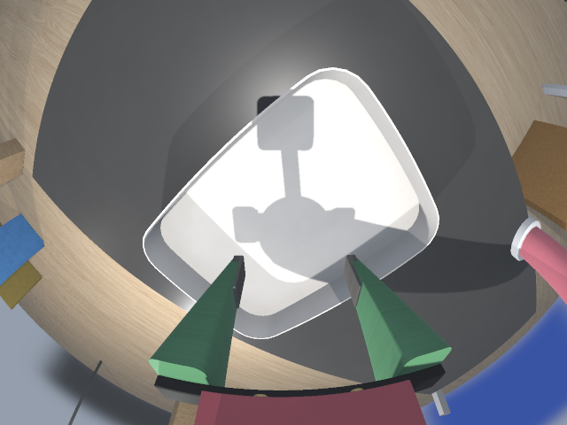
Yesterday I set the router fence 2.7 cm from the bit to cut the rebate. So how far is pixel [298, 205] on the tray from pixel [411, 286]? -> It comes to 22.9 cm.
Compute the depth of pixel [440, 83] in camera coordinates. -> Estimated at 18.9 cm.
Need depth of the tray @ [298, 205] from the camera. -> 25.2 cm or so.
